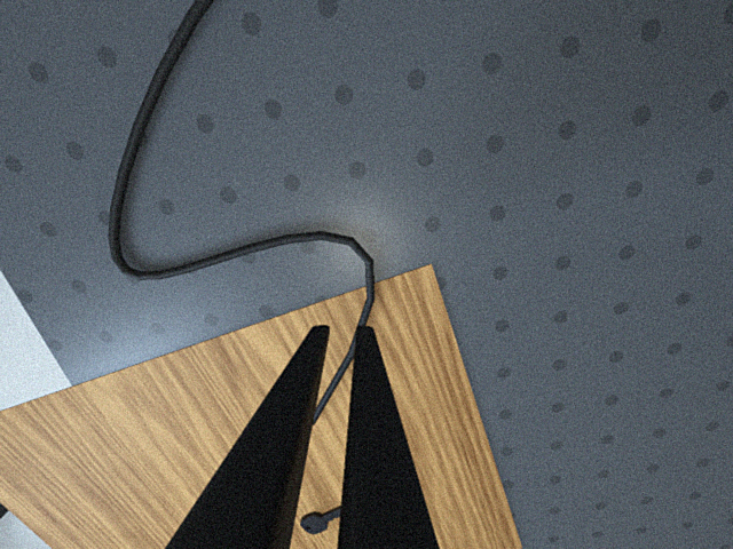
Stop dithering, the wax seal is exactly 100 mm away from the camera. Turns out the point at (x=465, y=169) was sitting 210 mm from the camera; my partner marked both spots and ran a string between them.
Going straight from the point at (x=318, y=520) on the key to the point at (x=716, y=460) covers 384 mm.
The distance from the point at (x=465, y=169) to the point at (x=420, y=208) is 38 mm.
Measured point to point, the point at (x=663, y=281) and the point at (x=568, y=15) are 194 mm apart.
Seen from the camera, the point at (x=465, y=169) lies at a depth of 210 mm.
